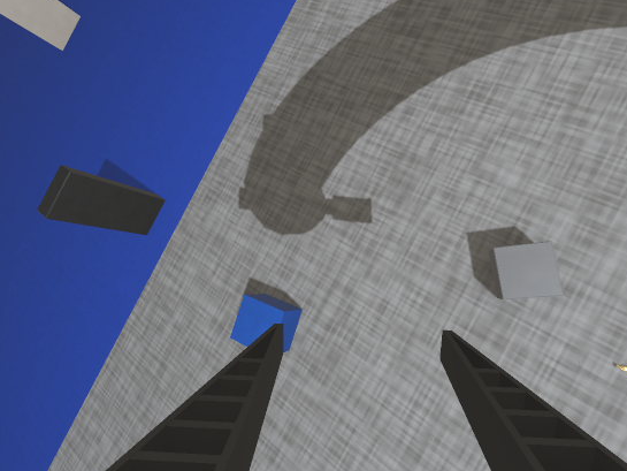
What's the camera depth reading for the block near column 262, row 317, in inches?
13.9
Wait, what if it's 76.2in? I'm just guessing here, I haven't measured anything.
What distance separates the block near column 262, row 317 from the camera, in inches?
13.9
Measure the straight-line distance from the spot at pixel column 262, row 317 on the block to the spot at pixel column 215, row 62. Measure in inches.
69.9
